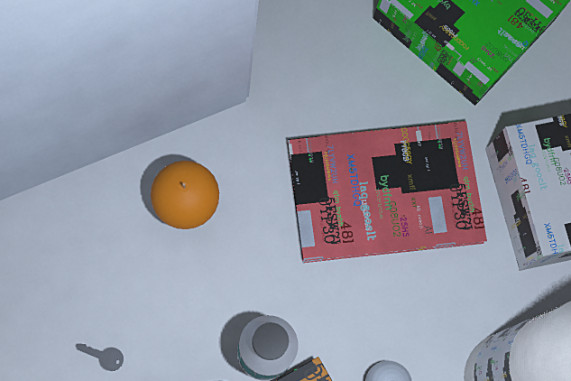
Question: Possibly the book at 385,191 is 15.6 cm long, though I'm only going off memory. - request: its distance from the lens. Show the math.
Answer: Real size ≈ 17.3 cm
Endpoints: (295, 201), (476, 181)
Apparent size = √((476 - 295)² + (201 - 181)²) = 182 px
Focal length ≈ 1080 px
Depth = focal length × real size / apparent size = 1080 × 17.3 / 182 = 102.7 cm
